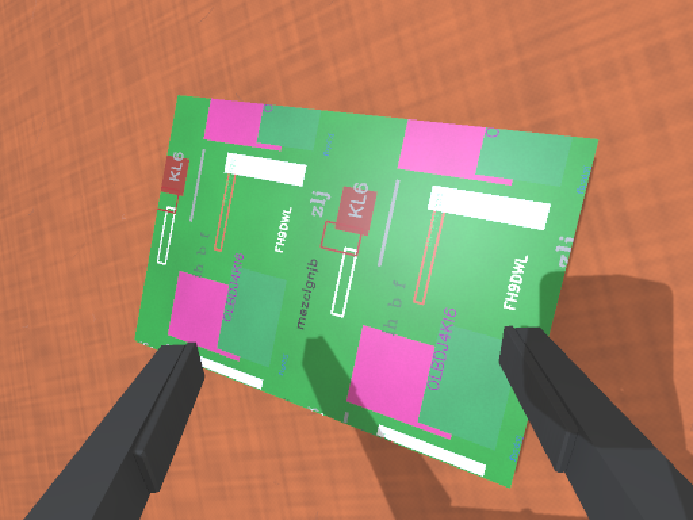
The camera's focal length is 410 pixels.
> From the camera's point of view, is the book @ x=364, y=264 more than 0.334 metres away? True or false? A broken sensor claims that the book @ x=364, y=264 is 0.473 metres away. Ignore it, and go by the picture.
False.
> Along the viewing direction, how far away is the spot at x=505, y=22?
Around 0.161 metres.
